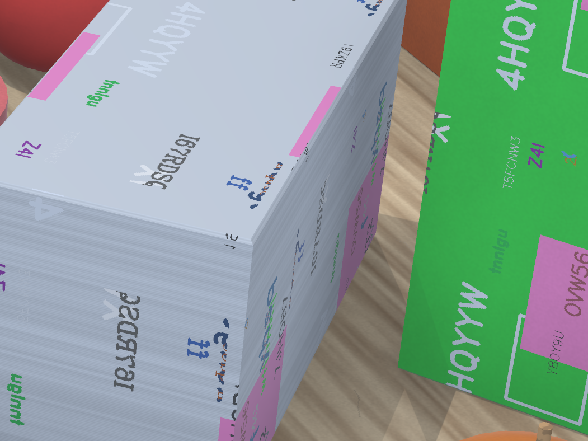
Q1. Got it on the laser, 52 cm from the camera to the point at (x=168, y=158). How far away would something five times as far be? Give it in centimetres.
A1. 260cm

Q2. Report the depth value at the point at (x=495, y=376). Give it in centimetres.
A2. 58.8cm

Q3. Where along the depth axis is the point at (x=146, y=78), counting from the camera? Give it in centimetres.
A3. 55.2cm

